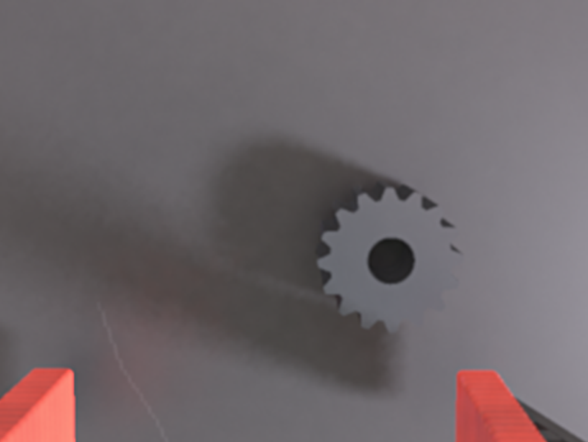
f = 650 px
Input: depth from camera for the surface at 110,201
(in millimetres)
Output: 144 millimetres
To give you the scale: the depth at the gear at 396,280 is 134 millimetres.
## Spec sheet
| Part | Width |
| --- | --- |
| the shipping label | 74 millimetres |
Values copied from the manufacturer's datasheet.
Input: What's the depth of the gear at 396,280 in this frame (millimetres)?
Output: 134 millimetres
